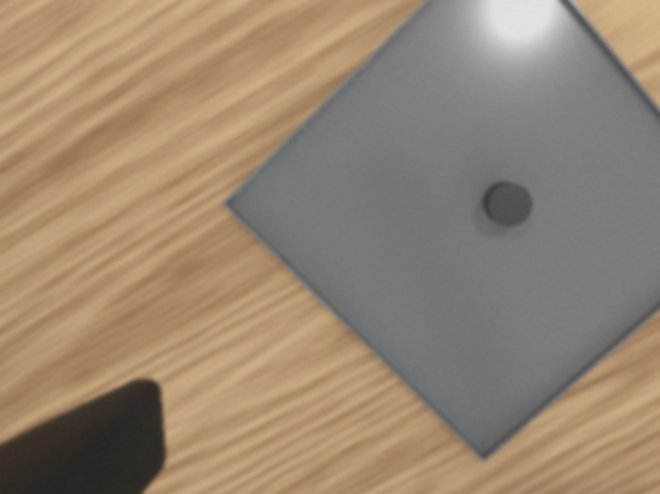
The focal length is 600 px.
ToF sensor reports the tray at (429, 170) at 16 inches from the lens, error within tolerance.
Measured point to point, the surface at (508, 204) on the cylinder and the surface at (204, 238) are 8 inches apart.
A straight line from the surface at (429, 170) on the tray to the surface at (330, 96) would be 3 inches long.
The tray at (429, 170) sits 16 inches from the camera.
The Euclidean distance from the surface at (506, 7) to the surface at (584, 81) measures 3 inches.
